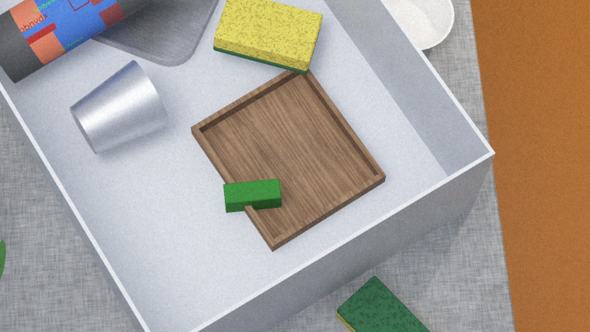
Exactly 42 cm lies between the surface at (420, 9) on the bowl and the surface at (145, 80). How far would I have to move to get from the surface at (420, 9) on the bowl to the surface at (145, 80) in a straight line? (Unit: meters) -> 0.42
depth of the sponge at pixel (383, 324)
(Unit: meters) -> 1.72
